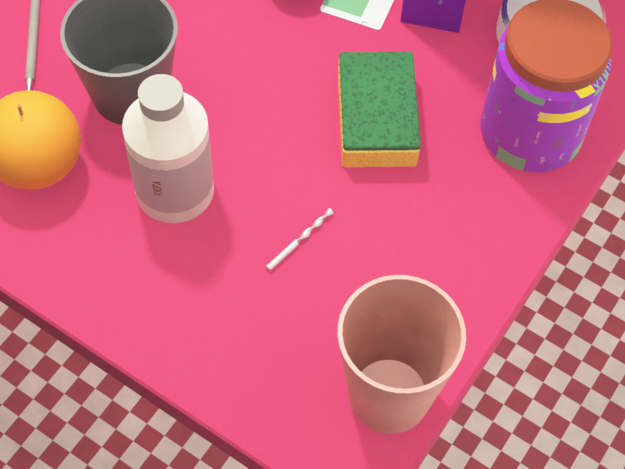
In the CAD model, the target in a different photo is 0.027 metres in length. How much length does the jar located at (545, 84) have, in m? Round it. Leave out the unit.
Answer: 0.14
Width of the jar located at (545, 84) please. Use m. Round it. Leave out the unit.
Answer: 0.08
